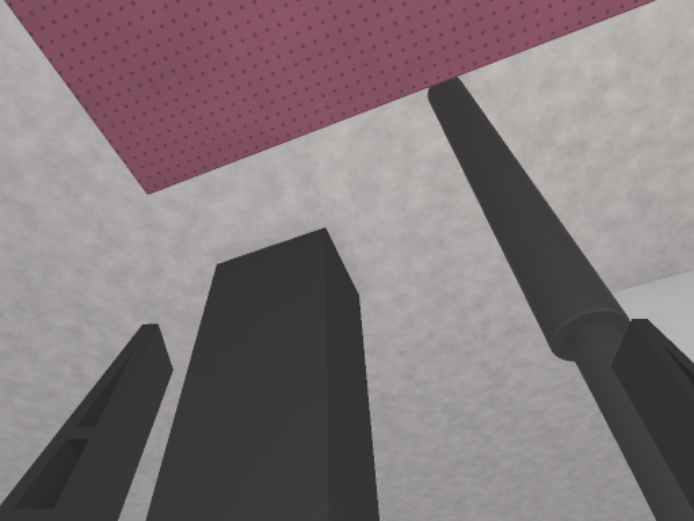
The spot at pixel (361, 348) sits 1373 millimetres from the camera.
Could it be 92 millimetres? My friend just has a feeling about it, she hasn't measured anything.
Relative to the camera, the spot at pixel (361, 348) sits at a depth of 1373 millimetres.
